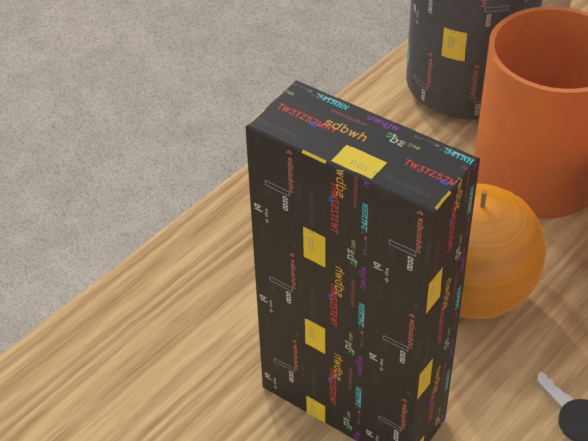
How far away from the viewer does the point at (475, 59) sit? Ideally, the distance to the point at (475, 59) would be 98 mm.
685 mm
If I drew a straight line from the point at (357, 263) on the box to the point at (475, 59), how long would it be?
256 mm
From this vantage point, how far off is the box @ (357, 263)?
470 mm
